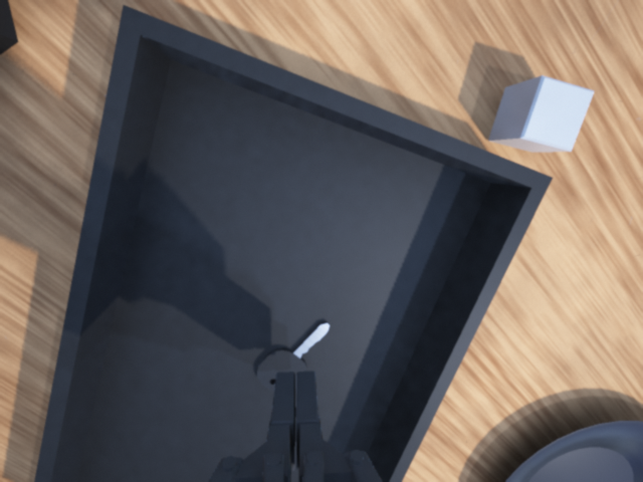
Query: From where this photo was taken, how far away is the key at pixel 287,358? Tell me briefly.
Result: It's about 184 mm away.
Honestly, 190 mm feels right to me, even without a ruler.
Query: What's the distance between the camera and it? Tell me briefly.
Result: Around 184 mm.
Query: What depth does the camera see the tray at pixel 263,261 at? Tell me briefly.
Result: Close to 172 mm.
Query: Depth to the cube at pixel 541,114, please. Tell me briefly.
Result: Estimated at 142 mm.
